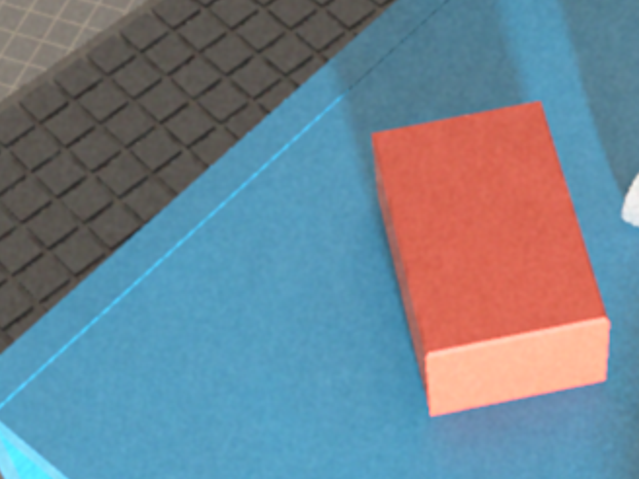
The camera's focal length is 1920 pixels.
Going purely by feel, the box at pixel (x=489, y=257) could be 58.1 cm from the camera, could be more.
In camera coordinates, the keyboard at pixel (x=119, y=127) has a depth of 85.4 cm.
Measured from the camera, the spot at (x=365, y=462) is 43.8 cm away.
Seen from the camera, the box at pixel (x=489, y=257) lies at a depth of 43.3 cm.
